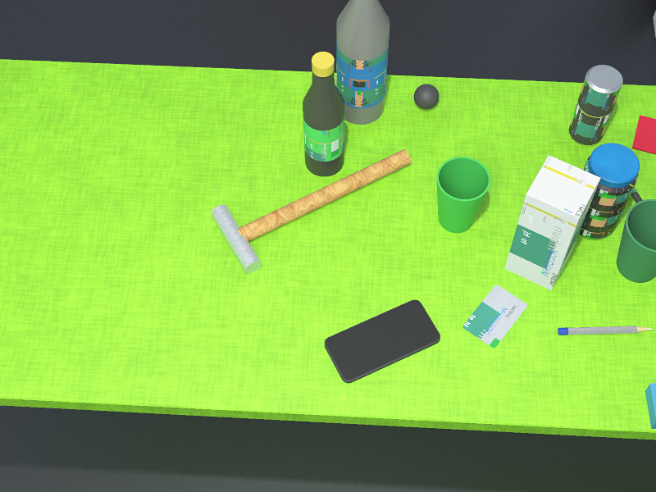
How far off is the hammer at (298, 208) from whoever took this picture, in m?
1.49 m
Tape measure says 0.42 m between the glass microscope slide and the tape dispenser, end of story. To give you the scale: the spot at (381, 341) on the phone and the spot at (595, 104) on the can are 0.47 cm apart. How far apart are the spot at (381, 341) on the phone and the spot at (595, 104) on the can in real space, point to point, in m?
That 0.47 cm doesn't fit this picture. I'd estimate 0.47 m.
